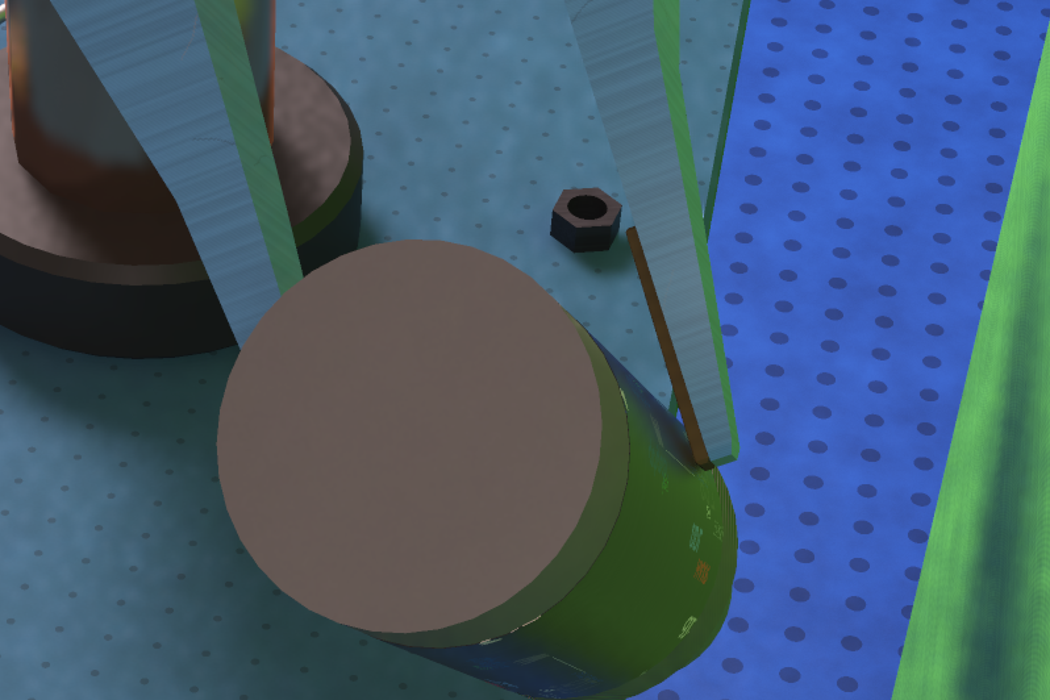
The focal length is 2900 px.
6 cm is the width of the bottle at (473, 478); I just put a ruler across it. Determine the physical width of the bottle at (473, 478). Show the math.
True size = 6.0 cm, as given
No estimate is needed, so the answer is 6.0 cm.
